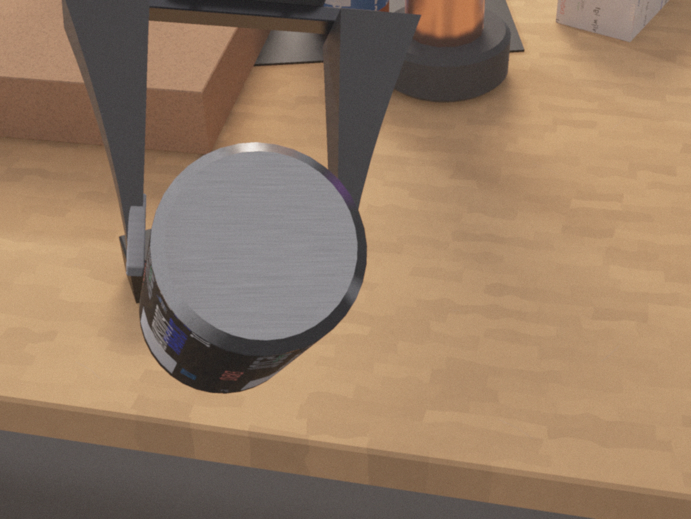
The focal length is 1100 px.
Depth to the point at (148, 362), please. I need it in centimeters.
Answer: ~59.2 cm
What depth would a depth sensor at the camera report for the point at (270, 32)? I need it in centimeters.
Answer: ~86.9 cm
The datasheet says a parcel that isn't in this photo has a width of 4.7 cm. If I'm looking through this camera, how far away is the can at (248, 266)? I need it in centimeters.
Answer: ~32.6 cm
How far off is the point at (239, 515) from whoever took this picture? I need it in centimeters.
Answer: ~147.2 cm
